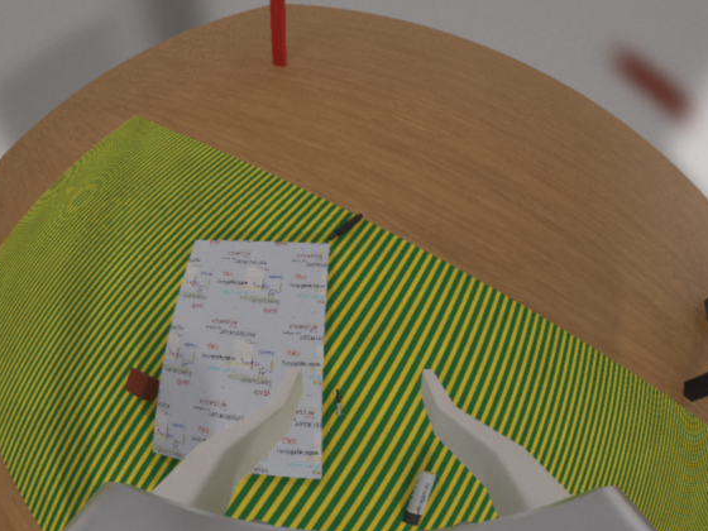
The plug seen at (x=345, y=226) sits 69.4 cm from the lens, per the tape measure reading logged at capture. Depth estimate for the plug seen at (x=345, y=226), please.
69.4 cm
